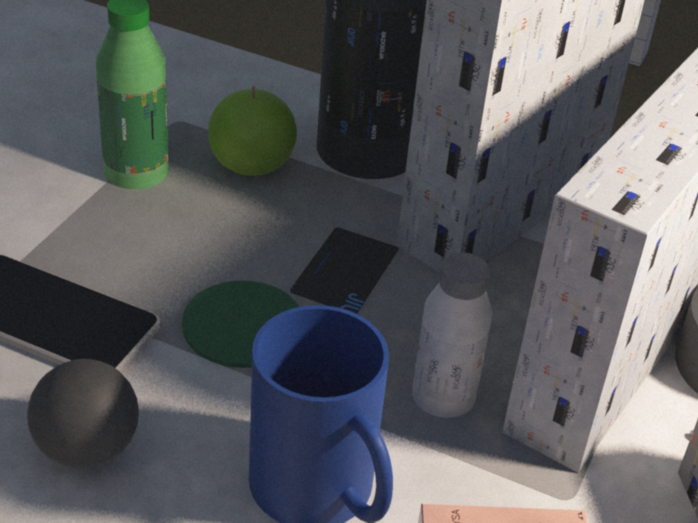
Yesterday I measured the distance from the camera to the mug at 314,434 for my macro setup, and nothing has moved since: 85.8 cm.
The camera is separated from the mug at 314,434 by 85.8 cm.
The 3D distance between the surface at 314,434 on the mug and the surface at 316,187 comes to 43.7 cm.
